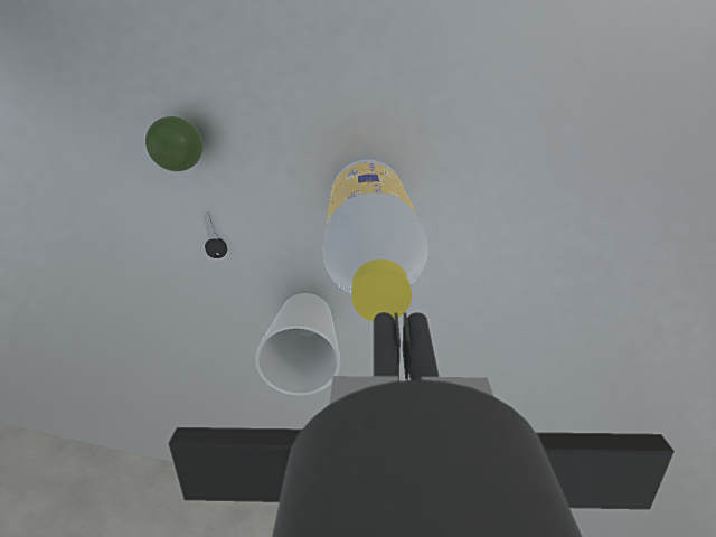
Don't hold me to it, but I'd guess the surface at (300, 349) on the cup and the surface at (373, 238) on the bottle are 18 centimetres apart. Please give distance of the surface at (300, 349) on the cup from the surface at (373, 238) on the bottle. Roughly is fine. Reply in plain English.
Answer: roughly 22 centimetres
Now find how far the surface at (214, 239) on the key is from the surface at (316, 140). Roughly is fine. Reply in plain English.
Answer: They're about 13 centimetres apart.
